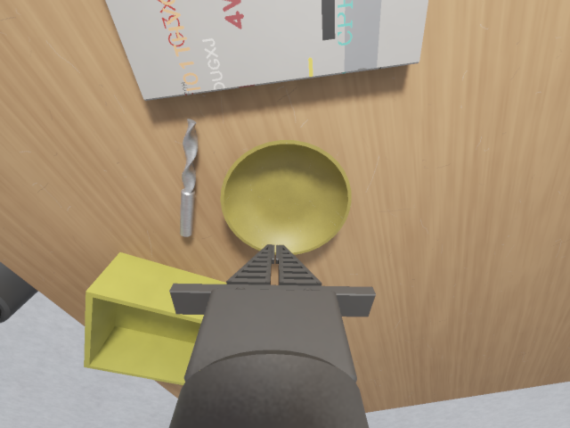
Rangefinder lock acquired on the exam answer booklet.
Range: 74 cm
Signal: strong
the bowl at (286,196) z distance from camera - 23.5 cm
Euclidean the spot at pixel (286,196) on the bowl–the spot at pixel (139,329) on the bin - 30 cm
